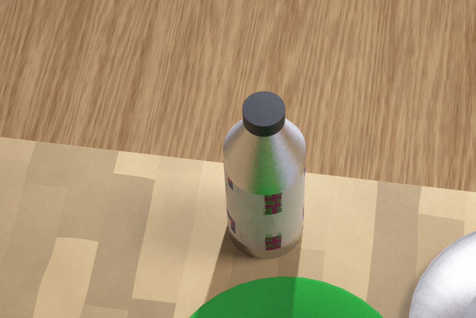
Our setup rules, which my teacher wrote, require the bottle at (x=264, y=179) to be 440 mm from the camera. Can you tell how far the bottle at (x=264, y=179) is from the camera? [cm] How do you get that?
True size ≈ 5.9 cm
Endpoints: (224, 176), (305, 173)
Apparent size = sqrt((305 - 224)^2 + (176 - 173)^2) = 81 px
Focal length ≈ 1280 px
Depth = focal length * true size / apparent size = 1280 * 5.9 / 81 = 93.2 cm
